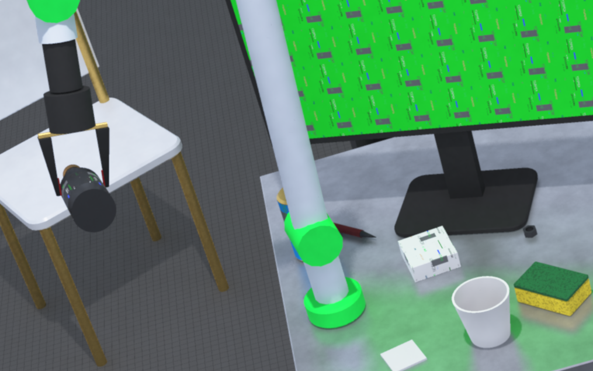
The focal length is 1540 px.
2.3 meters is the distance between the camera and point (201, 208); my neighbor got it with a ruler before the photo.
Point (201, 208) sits 2.3 meters from the camera.
